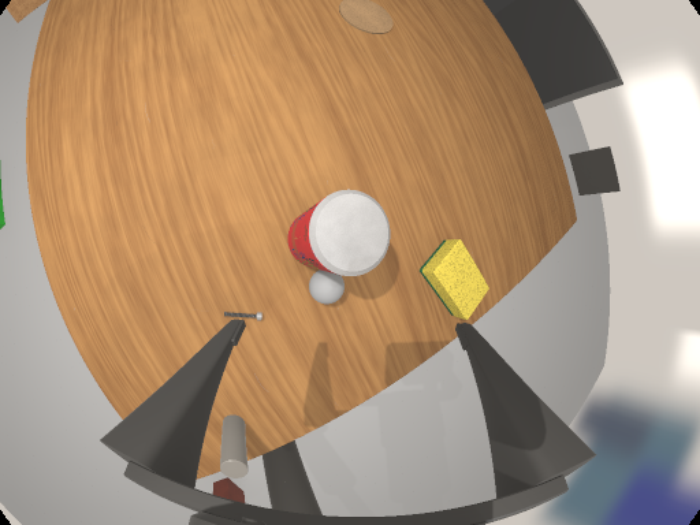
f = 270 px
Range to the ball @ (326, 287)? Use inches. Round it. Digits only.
11
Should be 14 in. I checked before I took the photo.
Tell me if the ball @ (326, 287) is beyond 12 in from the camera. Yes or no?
yes
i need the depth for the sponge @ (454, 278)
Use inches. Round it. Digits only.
17
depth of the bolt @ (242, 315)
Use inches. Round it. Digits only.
14
